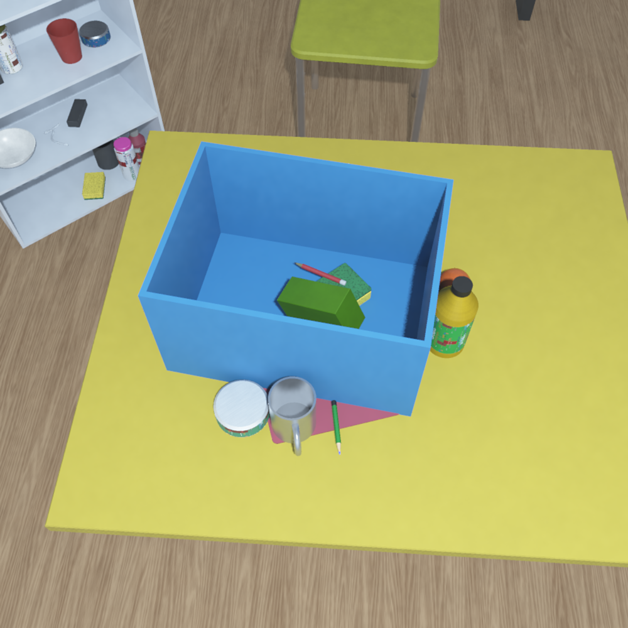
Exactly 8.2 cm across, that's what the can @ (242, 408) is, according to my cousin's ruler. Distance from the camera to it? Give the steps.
Actual size ≈ 8.2 cm (as stated)
Edge pixels: (214, 411), (268, 405)
Size in pixels = √((268 − 214)² + (411 − 405)²) = 54 px
Focal length ≈ 700 px
Depth = focal length × actual size ÷ size in pixels = 700 × 8.2 ÷ 54 = 106.3 cm
